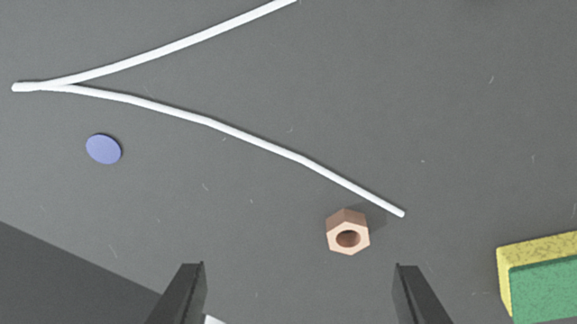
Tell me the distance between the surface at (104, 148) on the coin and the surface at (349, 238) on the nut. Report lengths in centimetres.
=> 16.5cm.
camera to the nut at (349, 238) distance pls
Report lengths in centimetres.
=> 27cm.
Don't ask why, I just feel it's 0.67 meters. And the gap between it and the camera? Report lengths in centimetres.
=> 27cm.
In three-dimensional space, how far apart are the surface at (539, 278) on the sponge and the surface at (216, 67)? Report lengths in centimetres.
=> 23.9cm.
